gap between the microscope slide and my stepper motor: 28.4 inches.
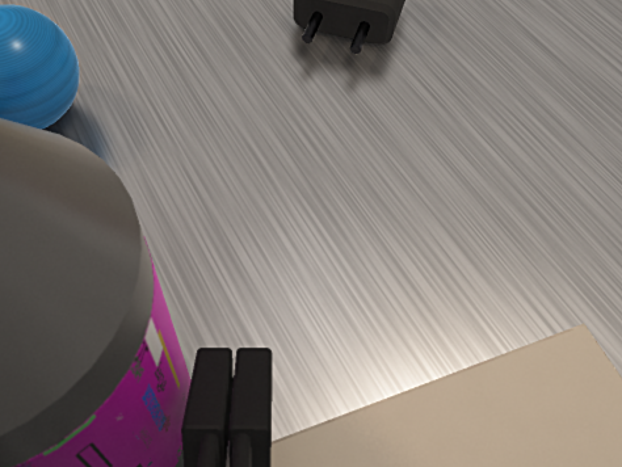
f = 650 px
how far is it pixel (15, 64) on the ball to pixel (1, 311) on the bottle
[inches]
5.5
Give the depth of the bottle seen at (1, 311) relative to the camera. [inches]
3.2
